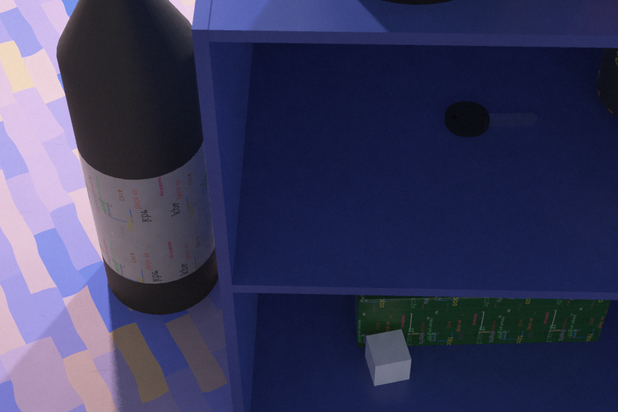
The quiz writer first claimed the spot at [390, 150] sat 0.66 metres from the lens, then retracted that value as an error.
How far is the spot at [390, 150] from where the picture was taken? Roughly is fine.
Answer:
Looks like 0.74 metres.
